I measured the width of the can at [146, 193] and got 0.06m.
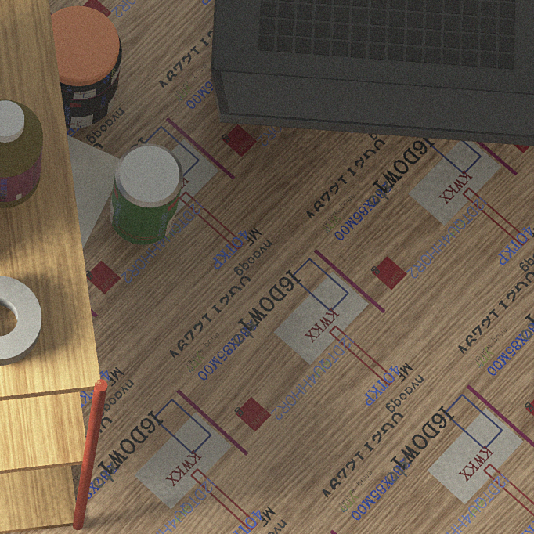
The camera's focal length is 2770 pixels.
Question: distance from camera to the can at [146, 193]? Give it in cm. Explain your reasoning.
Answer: Physical size: about 6.0 cm (from the question)
Opposite edges: (113, 187), (177, 201)
Apparent size = sqrt((177 - 113)^2 + (201 - 187)^2) = 66 px
Depth = focal length * physical size / apparent size = 2770 * 6.0 / 66 = 251.8 cm
